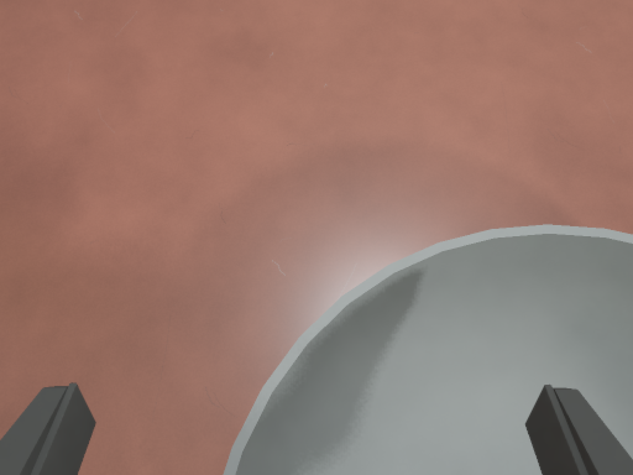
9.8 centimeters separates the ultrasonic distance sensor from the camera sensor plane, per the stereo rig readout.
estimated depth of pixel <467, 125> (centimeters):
25.7
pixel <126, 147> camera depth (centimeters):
26.1
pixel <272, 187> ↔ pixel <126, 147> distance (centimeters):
8
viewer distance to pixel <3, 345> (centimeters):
22.2
